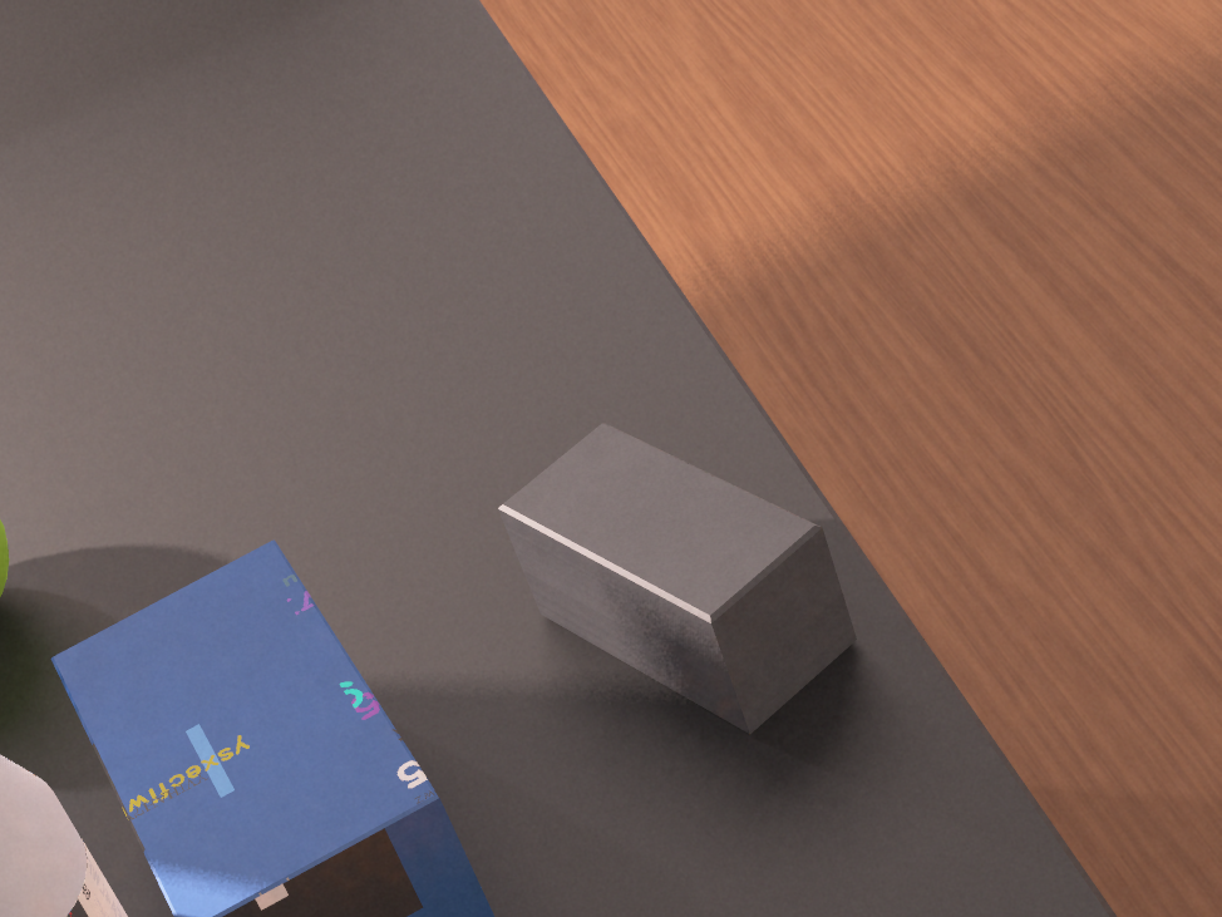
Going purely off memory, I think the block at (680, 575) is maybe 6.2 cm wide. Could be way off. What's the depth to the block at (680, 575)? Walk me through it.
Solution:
Actual span ~ 5.9 cm
Opposite edges: (626, 663), (729, 483)
Apparent span = sqrt((729 - 626)**2 + (663 - 483)**2) = 207 px
Focal length ~ 2720 px
Depth = focal length * actual span / apparent span = 2720 * 5.9 / 207 = 77.5 cm
